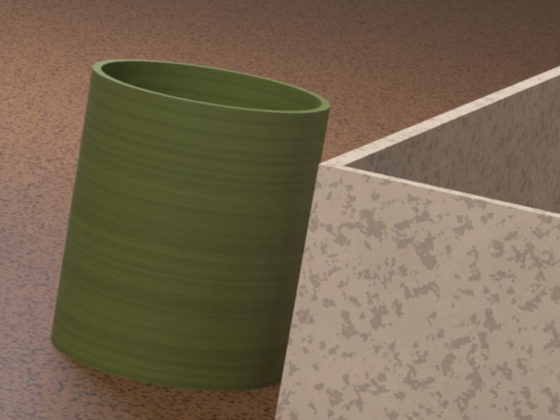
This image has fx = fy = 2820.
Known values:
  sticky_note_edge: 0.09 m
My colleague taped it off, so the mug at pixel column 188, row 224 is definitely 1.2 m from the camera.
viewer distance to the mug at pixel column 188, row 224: 1.2 m.
